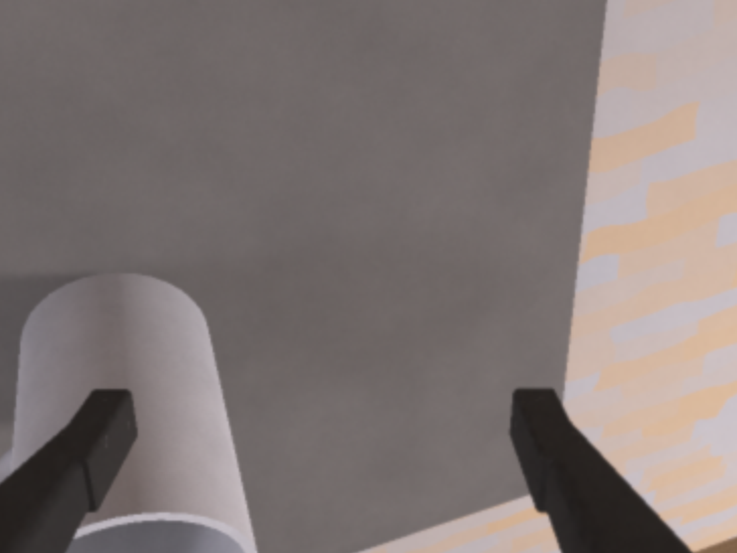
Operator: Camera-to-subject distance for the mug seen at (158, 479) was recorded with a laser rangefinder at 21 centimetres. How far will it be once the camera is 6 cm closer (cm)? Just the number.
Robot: 15
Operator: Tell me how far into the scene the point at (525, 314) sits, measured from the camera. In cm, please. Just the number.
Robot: 37.5
